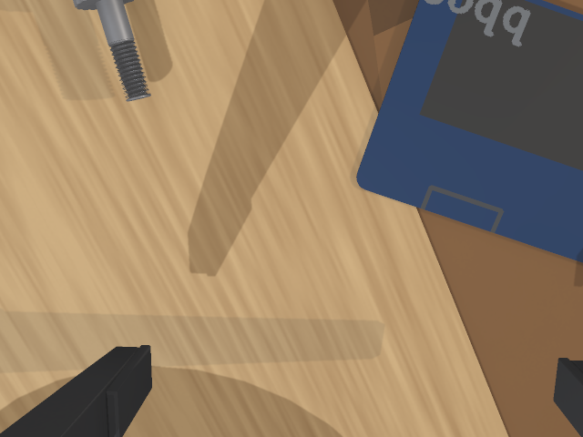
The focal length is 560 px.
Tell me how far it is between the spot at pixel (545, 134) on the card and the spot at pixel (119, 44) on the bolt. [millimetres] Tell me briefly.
~100 mm
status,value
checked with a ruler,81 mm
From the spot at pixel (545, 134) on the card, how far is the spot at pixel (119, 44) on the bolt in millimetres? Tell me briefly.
81 mm
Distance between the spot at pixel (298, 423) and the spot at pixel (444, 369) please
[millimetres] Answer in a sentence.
I get 35 mm.
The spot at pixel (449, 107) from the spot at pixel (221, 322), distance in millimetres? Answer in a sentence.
It comes to 65 mm.
